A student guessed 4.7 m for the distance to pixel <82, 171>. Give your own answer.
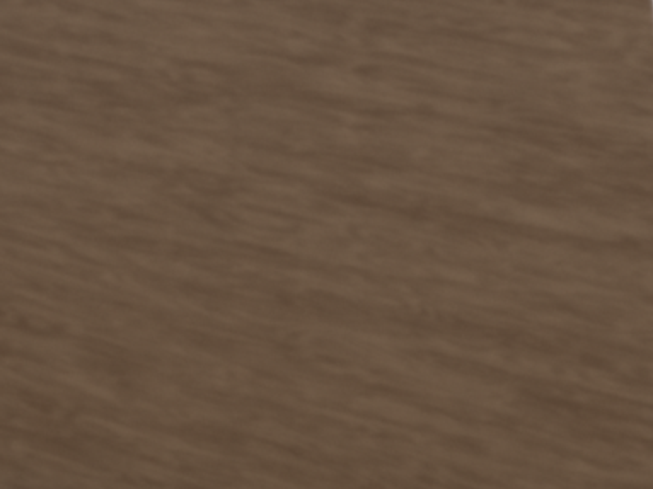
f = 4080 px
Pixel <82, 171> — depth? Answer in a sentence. Measured from the camera, pixel <82, 171> is 4.46 m away.
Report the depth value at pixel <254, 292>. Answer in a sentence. Relative to the camera, pixel <254, 292> sits at a depth of 4.26 m.
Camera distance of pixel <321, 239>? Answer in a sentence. The scene depth at pixel <321, 239> is 4.16 m.
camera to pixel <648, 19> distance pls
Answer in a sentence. The camera sees pixel <648, 19> at a depth of 3.74 m.
